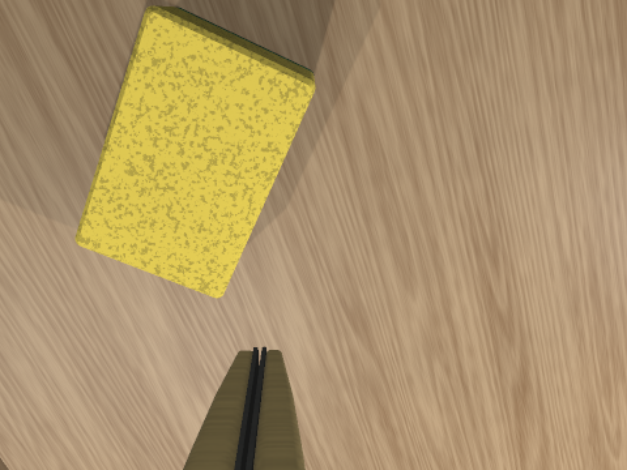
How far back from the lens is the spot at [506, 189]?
Around 0.251 m.
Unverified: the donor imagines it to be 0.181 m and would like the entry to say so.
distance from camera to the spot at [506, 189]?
Roughly 0.251 m from the viewpoint.
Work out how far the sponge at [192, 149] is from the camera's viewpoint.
The camera is 0.2 m from the sponge at [192, 149].
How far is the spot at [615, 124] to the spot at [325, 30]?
Somewhere around 0.138 m.
